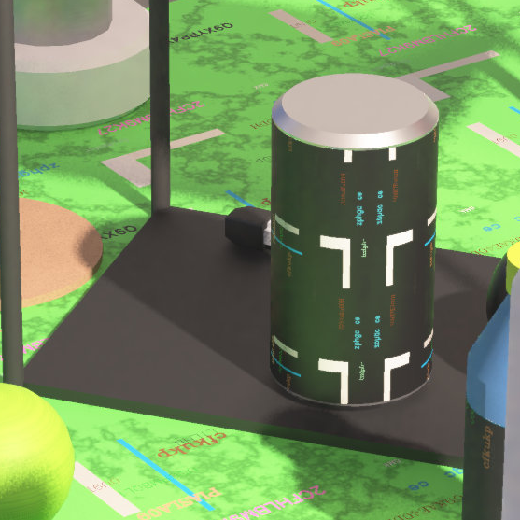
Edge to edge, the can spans 7cm.
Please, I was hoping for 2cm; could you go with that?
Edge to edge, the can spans 7cm.
